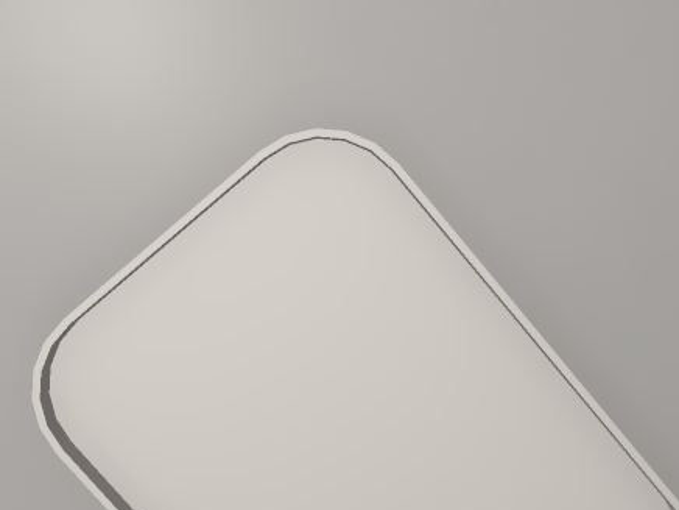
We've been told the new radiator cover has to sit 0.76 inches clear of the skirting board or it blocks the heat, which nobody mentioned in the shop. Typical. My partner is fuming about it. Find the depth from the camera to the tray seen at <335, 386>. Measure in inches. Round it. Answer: Somewhere near 9 inches.
